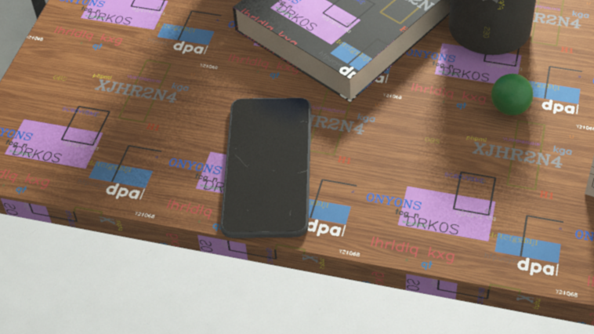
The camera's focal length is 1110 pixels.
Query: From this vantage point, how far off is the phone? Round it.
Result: 40 inches
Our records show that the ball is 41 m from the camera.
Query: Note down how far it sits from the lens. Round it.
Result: Roughly 41 inches. The 41 m figure must have the wrong number or unit.
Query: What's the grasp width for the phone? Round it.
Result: 3 inches
